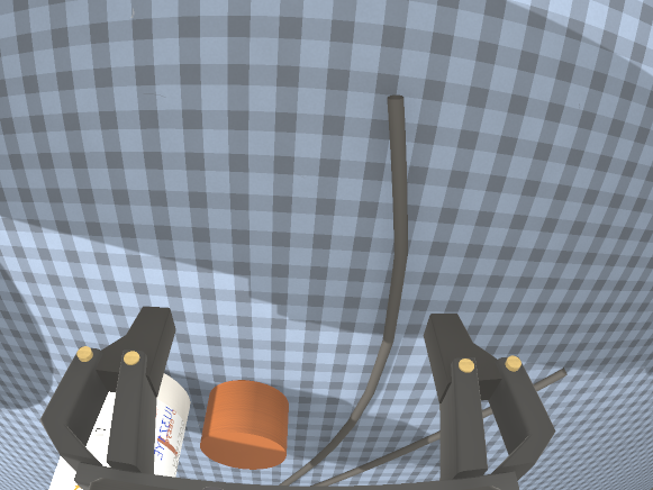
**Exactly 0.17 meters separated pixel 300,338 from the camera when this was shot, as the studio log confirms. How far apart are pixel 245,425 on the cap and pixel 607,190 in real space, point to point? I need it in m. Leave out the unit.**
0.173

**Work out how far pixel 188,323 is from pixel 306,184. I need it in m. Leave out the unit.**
0.079

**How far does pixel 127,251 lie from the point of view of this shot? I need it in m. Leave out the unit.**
0.142

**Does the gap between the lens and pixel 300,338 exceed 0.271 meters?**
No

